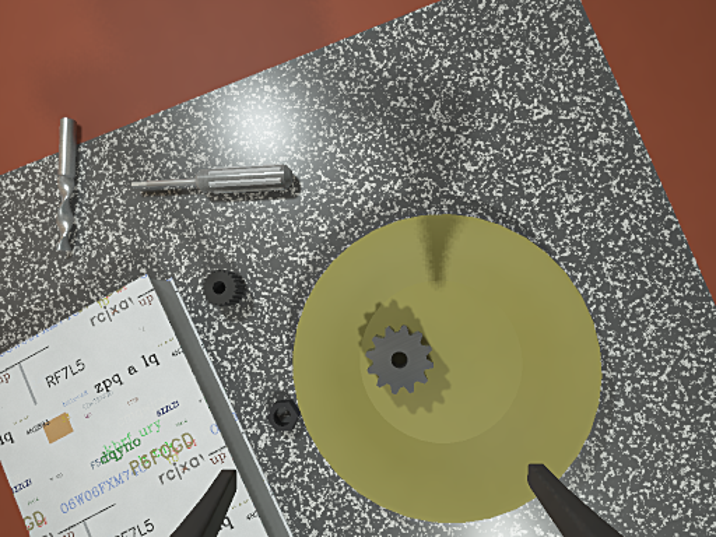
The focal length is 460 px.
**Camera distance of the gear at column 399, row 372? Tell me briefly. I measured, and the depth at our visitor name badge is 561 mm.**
It's about 243 mm away.

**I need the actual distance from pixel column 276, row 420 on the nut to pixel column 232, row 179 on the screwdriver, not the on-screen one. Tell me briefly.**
Approximately 144 mm.

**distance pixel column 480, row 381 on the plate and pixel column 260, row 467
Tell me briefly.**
Around 138 mm, point to point.

